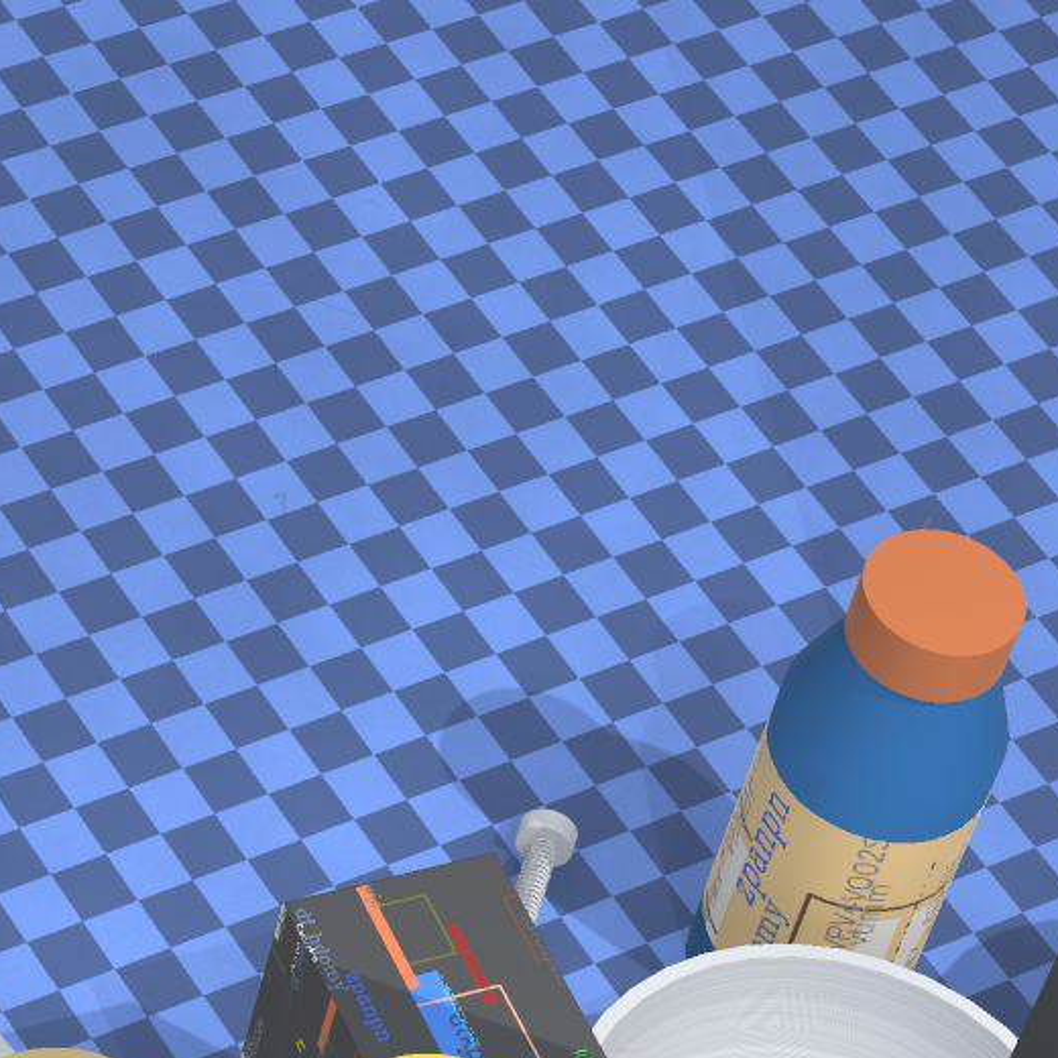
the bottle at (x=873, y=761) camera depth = 96.9 cm
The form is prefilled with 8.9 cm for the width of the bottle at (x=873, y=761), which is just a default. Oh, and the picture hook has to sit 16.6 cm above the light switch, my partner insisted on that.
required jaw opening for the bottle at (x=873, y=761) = 4.2 cm
